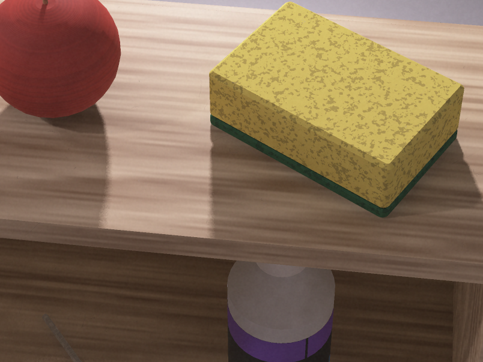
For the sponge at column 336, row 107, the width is 0.075 meters.
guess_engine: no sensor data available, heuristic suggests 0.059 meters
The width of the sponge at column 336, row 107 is 0.075 meters.
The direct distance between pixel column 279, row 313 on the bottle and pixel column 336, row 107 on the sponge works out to 0.148 meters.
